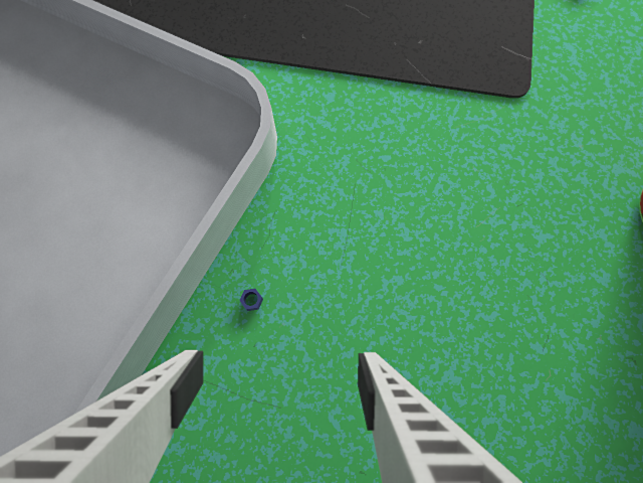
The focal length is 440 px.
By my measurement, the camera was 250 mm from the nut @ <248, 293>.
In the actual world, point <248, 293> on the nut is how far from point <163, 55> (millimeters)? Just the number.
172
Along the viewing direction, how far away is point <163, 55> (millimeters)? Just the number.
292
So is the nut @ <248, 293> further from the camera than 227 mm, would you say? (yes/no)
yes
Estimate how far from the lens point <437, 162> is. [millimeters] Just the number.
280
